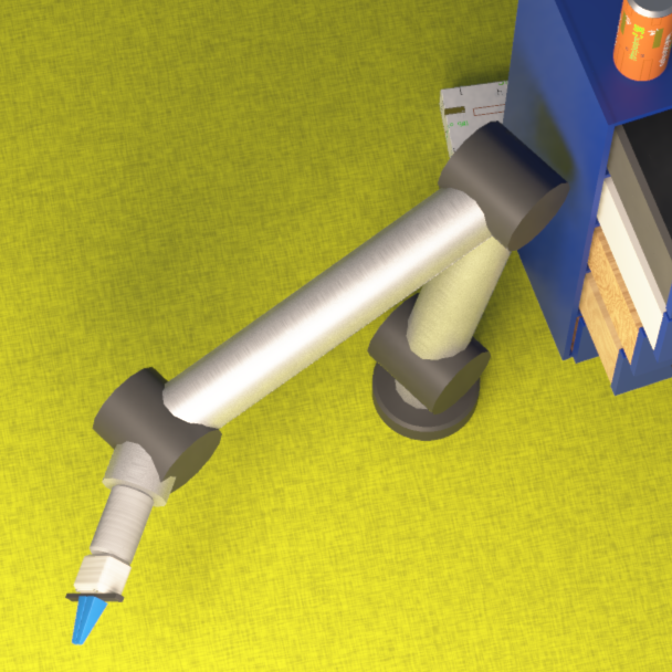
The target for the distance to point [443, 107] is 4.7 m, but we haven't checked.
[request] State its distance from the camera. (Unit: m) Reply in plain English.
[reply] Seen from the camera, point [443, 107] lies at a depth of 3.83 meters.
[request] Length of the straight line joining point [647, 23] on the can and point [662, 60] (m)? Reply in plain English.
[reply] The direct distance between point [647, 23] on the can and point [662, 60] works out to 0.09 meters.
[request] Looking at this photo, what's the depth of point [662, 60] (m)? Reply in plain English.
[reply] Point [662, 60] is at a depth of 3.2 meters.
